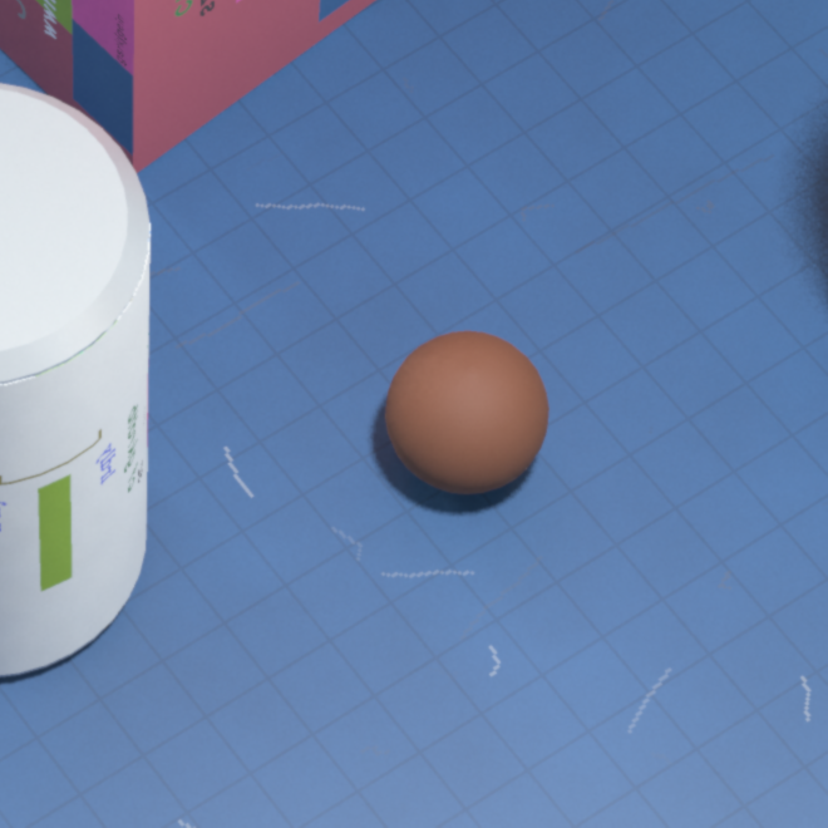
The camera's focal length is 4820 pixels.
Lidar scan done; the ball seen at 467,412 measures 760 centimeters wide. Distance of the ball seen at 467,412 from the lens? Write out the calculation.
760 centimeters can't be right, so I'll go by the picture.
Actual span ~ 3.3 cm
Endpoints: (385, 412), (548, 412)
Span in the image = 548 - 385 = 163 px
Distance from the camera = focal length * actual span / span in the image = 4820 * 3.3 / 163 = 97.6 cm
